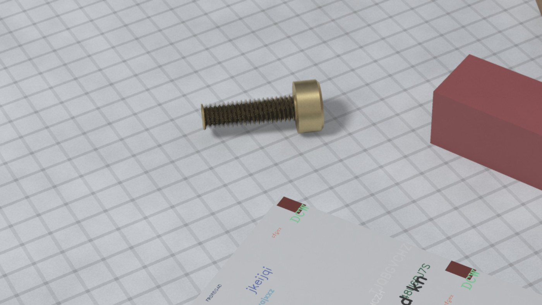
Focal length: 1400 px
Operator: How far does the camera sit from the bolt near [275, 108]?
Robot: 0.808 meters
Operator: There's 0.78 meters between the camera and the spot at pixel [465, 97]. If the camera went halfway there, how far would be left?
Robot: 0.39 meters
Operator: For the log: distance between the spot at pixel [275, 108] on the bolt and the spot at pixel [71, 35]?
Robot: 0.165 meters
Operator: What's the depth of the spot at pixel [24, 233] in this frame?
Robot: 0.766 meters
